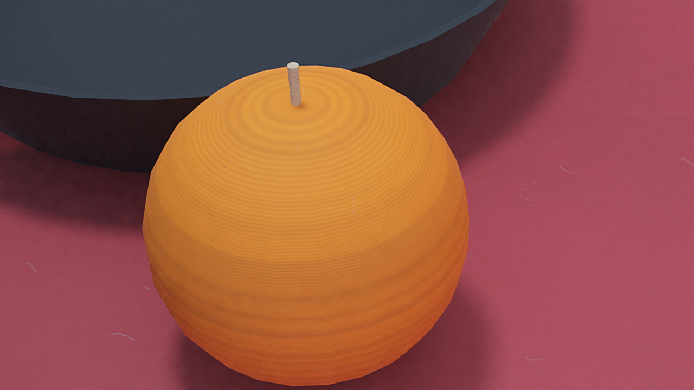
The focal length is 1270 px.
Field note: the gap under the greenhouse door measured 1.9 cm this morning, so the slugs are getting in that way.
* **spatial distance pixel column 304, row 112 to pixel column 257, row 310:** 4.6 cm
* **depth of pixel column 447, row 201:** 29.3 cm
